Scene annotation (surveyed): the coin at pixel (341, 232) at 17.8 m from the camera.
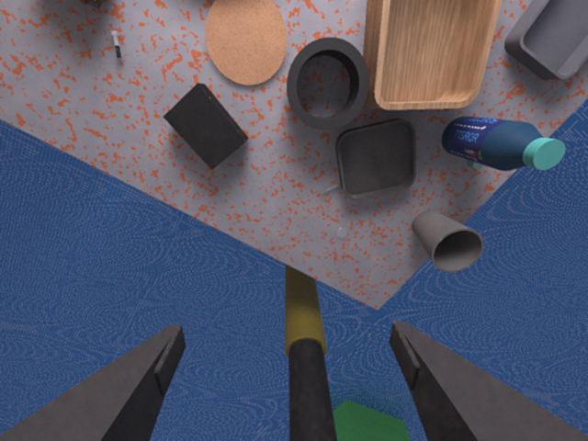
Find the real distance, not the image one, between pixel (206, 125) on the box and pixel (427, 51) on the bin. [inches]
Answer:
Roughly 12 inches
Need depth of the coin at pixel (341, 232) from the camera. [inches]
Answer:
I think there's been a mix-up: it looks like 17.8 inches, not 17.8 m.
